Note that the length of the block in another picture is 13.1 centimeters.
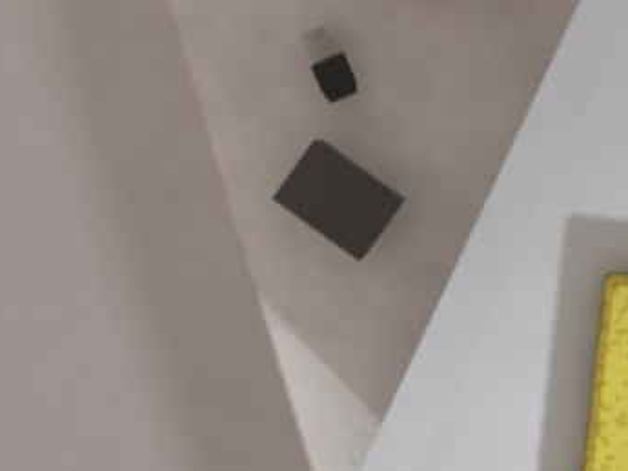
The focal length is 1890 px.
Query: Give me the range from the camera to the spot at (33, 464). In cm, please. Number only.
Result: 185
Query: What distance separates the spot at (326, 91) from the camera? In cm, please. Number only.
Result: 91.1
